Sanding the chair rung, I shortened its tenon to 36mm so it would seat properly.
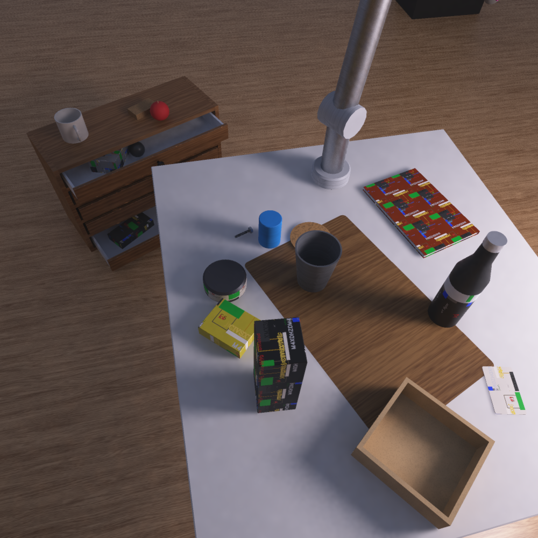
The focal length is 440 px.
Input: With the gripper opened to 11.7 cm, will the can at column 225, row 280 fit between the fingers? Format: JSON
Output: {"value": true}
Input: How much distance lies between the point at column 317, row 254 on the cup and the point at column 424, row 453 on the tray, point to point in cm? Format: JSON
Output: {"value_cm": 39.9}
